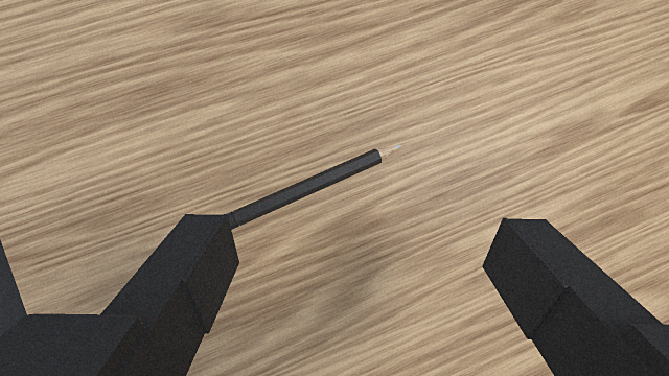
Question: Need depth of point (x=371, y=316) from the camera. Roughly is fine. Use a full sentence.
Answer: Relative to the camera, point (x=371, y=316) sits at a depth of 15 centimeters.

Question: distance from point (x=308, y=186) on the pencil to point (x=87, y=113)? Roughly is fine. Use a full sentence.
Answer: Point (x=308, y=186) on the pencil and point (x=87, y=113) are 13 centimeters apart.

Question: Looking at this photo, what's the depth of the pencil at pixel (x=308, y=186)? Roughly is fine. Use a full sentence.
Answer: Measured from the camera, the pencil at pixel (x=308, y=186) is 14 centimeters away.

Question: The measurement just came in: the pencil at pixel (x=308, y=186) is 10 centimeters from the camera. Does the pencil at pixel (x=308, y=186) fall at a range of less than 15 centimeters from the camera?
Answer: Yes.

